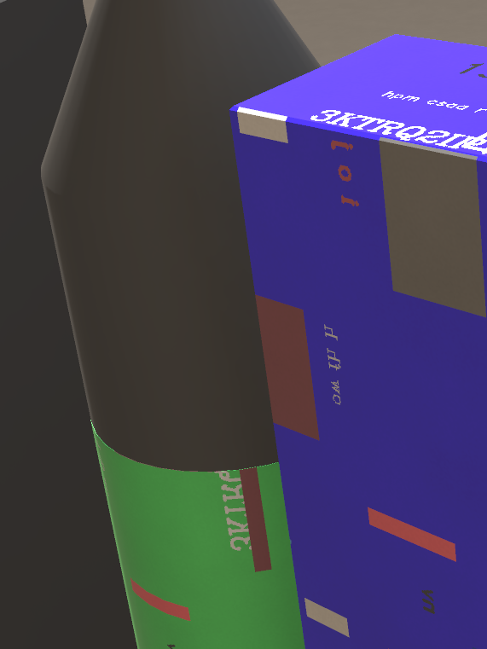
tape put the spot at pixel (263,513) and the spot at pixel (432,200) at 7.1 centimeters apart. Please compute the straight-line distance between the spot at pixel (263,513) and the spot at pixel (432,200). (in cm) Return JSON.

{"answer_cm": 7.1}

